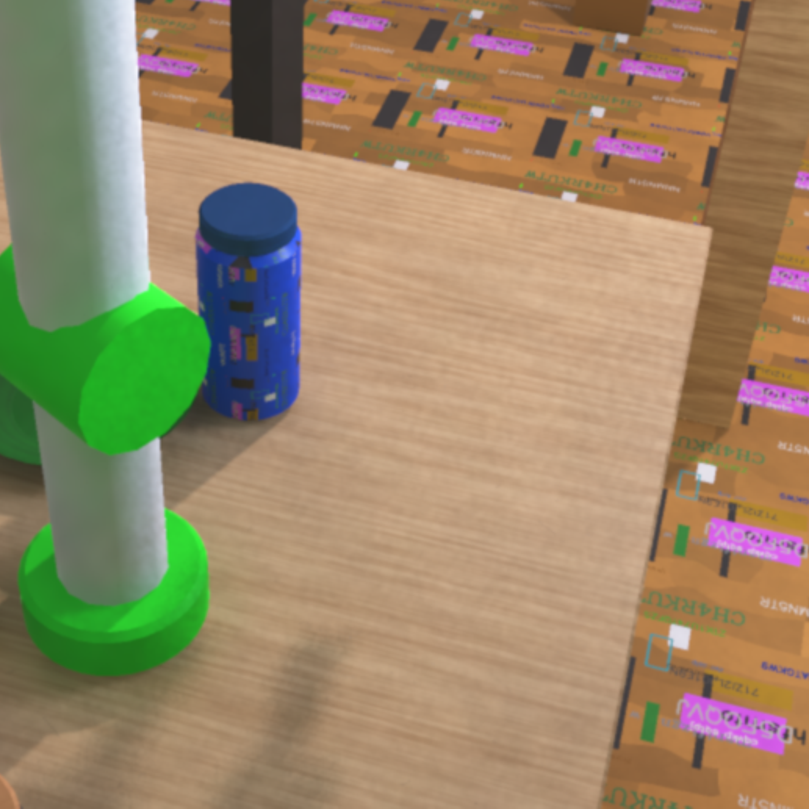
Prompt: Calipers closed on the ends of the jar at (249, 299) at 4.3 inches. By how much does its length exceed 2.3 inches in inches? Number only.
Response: 2

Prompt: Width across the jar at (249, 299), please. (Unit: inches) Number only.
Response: 1.7

